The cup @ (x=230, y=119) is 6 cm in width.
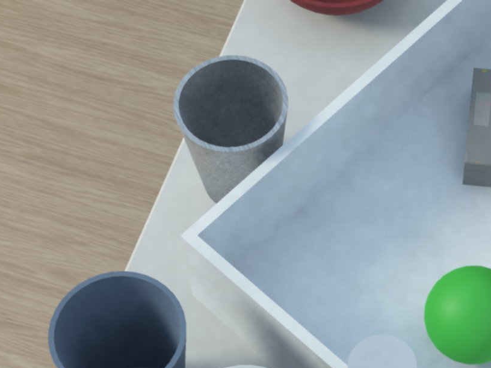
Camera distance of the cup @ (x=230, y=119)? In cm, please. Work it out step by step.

Real span = 6.0 cm (from the question)
Edges: (186, 142), (287, 100)
Span in the image = sqrt((287 - 186)^2 + (142 - 100)^2) = 109 px
Focal length ≈ 1680 px
Distance = focal length * real span / span in the image = 1680 * 6.0 / 109 = 92.5 cm
